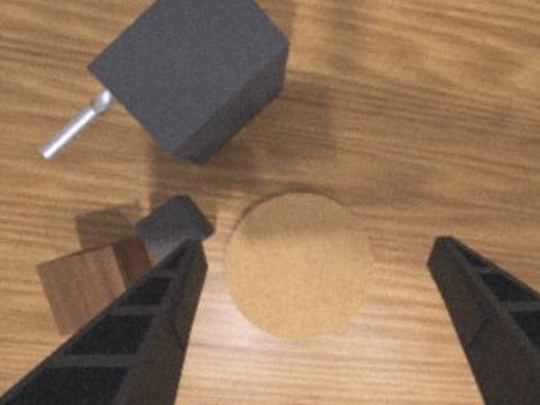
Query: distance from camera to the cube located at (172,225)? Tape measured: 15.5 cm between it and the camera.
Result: 15.5 cm
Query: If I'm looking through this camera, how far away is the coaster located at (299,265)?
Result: 17.9 cm
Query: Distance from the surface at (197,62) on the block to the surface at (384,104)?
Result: 11.1 cm
